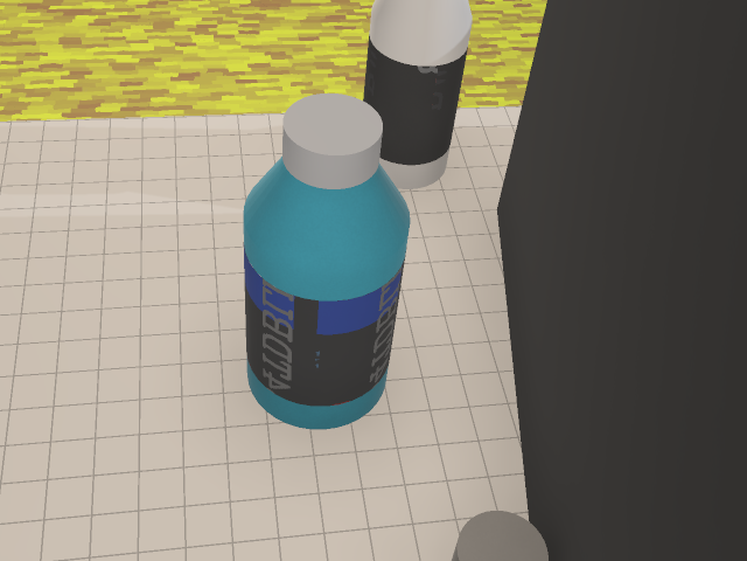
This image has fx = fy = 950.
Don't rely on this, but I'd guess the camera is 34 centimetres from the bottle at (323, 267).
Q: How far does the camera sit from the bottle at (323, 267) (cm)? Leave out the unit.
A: 29
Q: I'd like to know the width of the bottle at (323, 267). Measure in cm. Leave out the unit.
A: 5
